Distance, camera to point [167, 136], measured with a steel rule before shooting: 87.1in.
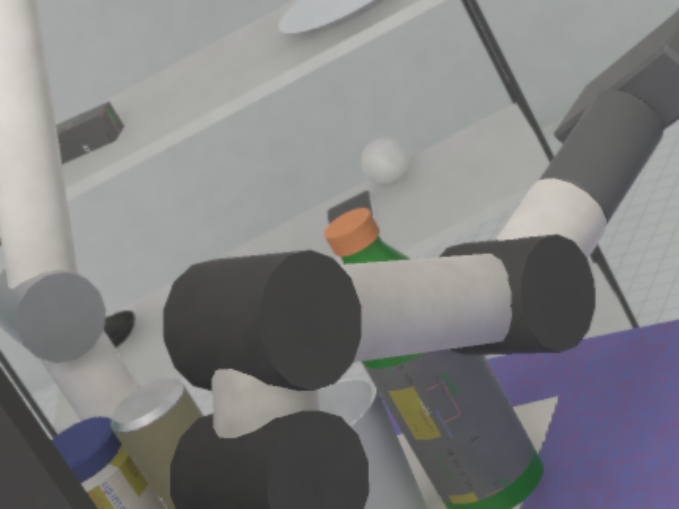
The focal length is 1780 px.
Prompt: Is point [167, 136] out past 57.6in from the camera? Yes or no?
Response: Yes.

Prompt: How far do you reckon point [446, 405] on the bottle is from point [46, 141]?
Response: Roughly 14.1in.

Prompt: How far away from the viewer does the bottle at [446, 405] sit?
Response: Roughly 41in.

